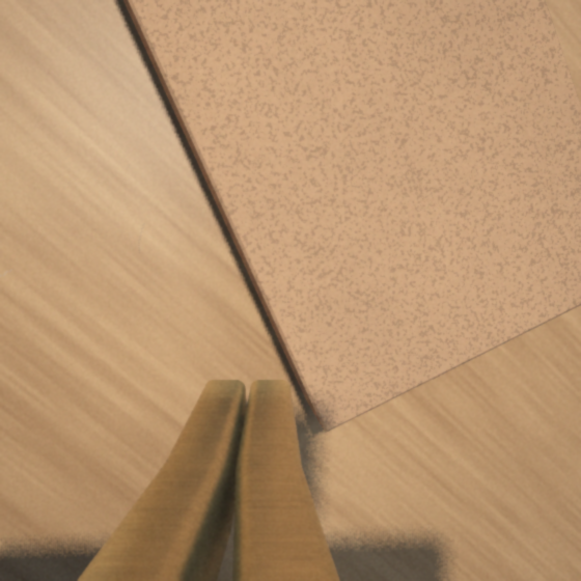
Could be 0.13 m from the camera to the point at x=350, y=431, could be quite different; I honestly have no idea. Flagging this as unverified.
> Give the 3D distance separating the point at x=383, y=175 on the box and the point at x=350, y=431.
about 0.084 m
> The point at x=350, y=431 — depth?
about 0.159 m
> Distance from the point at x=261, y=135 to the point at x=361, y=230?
about 0.034 m
